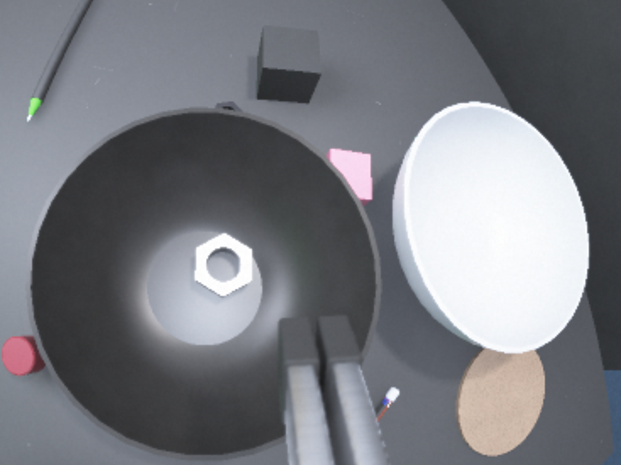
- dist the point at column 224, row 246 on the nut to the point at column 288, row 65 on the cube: 12.6 cm.
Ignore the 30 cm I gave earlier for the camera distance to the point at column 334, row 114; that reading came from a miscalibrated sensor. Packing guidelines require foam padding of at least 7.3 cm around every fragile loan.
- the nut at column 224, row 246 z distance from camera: 22.5 cm.
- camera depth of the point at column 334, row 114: 28.9 cm.
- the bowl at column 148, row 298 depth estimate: 22.3 cm.
